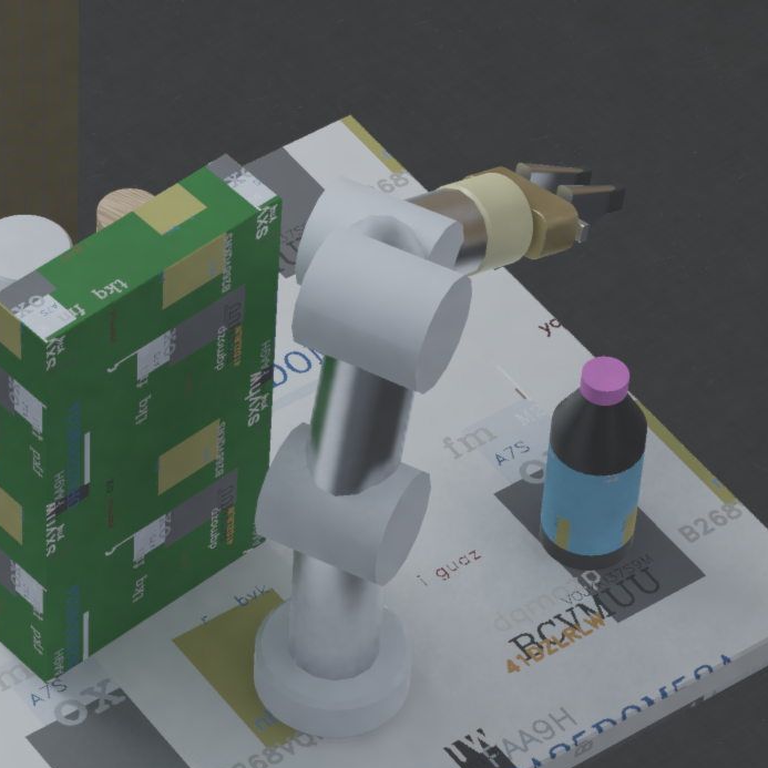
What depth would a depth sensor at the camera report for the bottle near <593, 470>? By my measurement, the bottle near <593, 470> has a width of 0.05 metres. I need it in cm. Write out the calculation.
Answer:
Physical span = 5.0 cm (given)
Opposite edges: (548, 458), (641, 469)
Span in the image = √((641 - 548)² + (469 - 458)²) = 94 px
Focal length ≈ 5000 px
Depth = focal length × physical span / span in the image = 5000 × 5.0 / 94 = 266.0 cm
